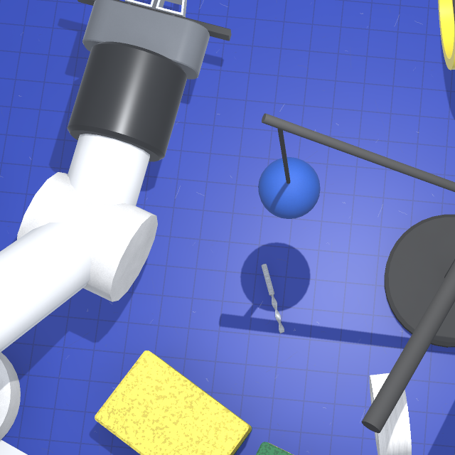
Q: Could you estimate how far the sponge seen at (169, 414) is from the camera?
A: approximately 0.82 m
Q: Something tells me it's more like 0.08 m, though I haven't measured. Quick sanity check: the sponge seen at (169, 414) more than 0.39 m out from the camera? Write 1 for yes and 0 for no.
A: 1
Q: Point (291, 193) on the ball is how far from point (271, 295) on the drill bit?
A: approximately 0.21 m
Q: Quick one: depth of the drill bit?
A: approximately 0.87 m
